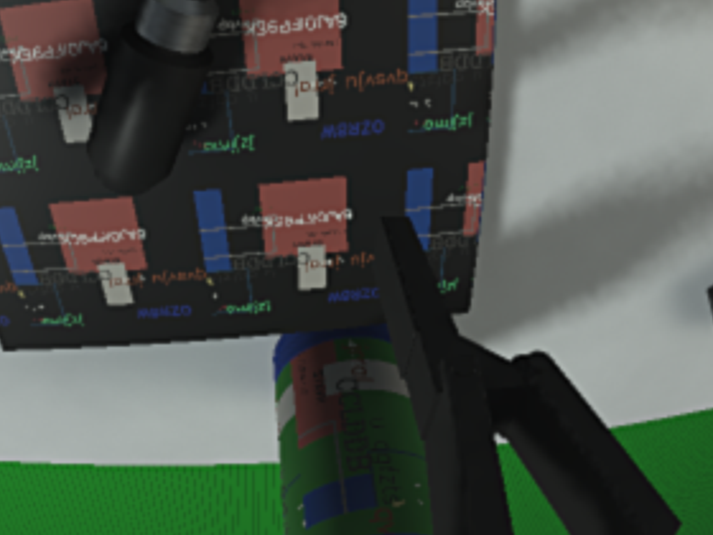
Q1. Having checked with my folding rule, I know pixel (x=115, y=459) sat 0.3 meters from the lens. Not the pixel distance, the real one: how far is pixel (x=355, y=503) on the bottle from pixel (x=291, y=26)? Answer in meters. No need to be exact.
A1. 0.12 meters

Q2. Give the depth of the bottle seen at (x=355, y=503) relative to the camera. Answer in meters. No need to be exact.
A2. 0.2 meters

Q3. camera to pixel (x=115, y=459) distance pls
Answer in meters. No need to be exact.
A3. 0.3 meters

